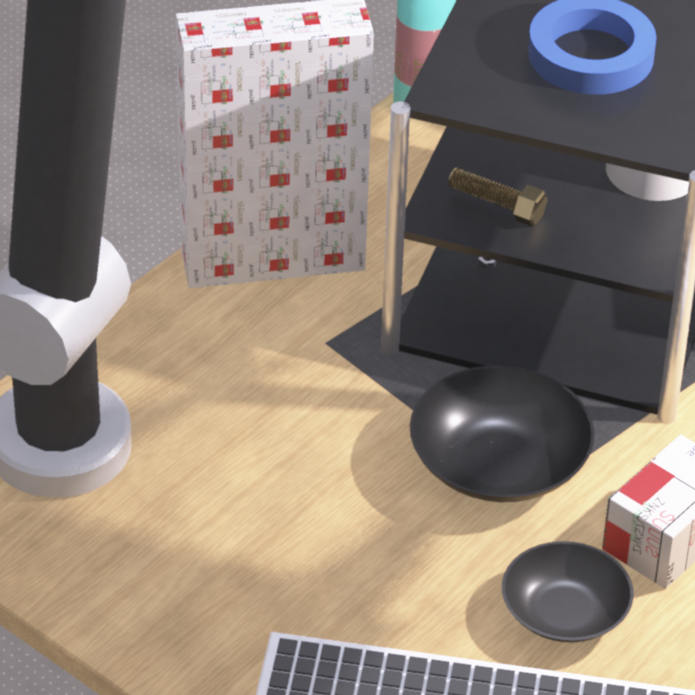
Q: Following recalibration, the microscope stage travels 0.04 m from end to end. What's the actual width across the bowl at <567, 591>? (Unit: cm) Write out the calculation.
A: Depth ≈ 262.5 cm
Edges: (501, 591), (633, 591)
Apparent size = 633 - 501 = 132 px
Focal length ≈ 2980 px
Actual size = depth × apparent size / focal length = 262.5 × 132 / 2980 = 11.6 cm
